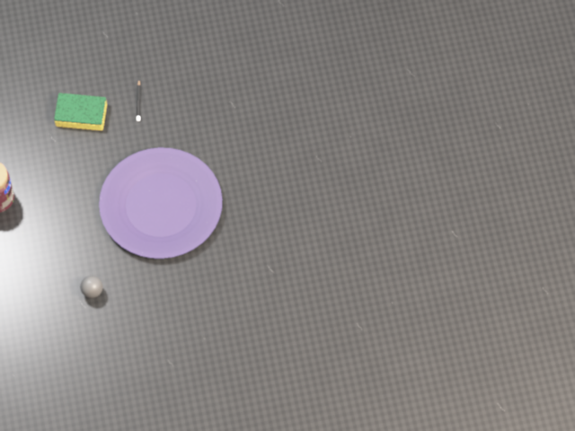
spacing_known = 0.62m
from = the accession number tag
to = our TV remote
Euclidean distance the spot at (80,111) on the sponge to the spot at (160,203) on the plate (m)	0.25
